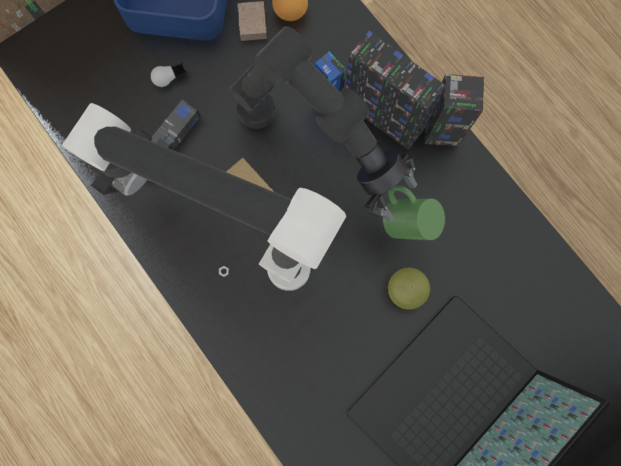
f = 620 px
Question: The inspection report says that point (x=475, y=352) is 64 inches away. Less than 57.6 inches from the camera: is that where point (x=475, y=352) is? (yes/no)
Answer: No.

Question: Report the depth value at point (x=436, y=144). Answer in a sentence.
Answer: The camera is 68.8 inches from point (x=436, y=144).

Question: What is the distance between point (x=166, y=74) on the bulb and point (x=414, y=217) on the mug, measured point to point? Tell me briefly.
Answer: Straight line: 32.9 inches.

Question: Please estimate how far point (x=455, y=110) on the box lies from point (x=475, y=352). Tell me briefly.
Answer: Straight line: 24.9 inches.

